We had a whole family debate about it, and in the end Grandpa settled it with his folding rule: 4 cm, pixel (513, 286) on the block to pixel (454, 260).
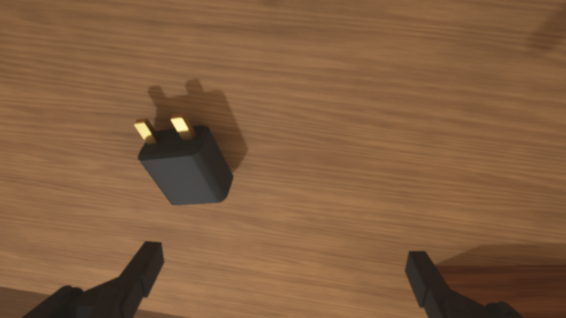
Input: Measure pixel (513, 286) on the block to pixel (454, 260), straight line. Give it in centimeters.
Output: 4 cm
